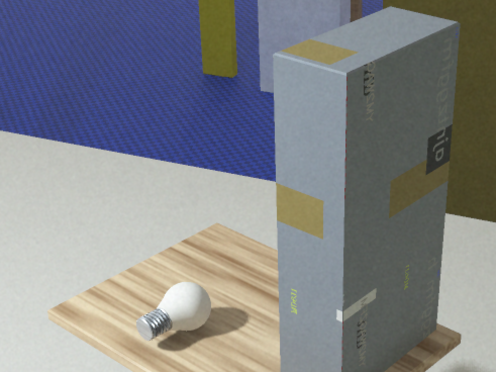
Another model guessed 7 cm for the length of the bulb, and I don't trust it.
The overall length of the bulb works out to 4 cm.
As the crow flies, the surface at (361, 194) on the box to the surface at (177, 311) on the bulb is 14 cm.
